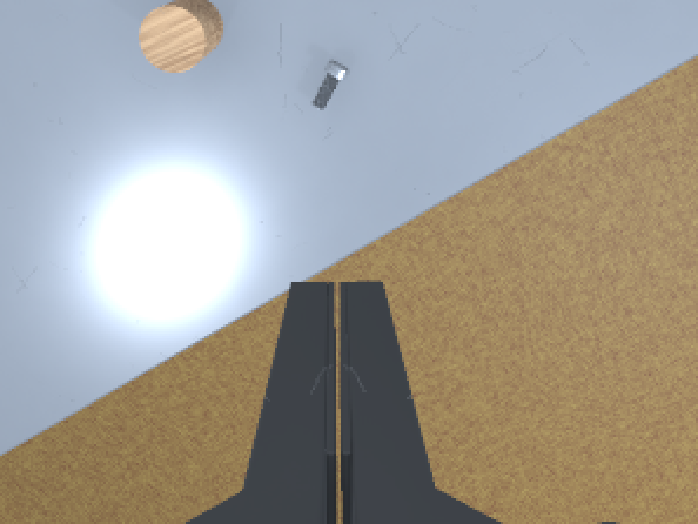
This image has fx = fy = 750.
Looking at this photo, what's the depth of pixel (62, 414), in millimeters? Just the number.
495
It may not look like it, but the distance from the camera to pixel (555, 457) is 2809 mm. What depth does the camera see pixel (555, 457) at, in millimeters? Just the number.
2809
